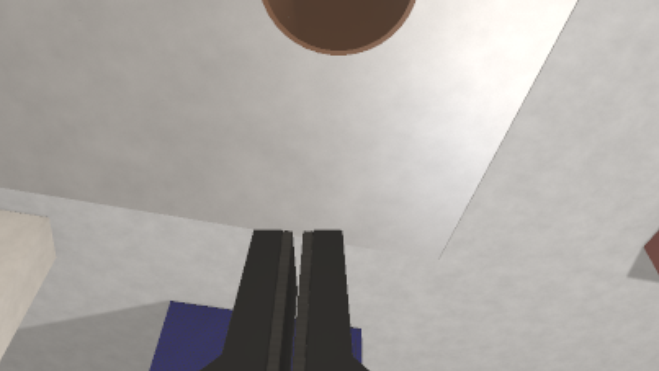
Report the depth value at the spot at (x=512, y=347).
about 186.6 cm

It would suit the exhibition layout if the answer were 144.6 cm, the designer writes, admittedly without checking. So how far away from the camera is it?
about 186.6 cm

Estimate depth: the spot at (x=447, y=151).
about 48.4 cm

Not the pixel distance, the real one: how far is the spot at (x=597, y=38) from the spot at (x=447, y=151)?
about 79.6 cm

